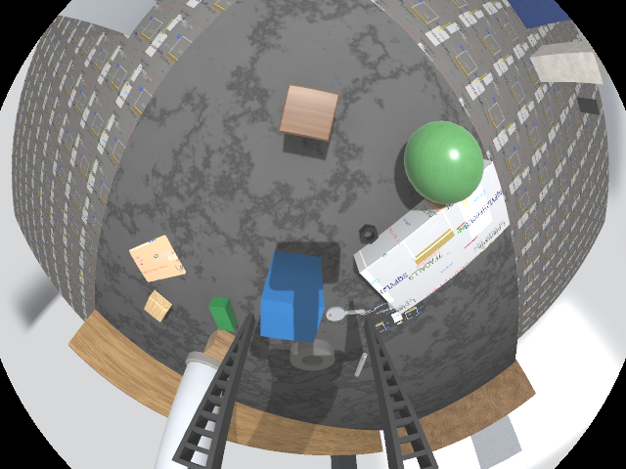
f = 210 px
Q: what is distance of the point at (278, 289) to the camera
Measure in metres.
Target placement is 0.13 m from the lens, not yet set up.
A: 0.156
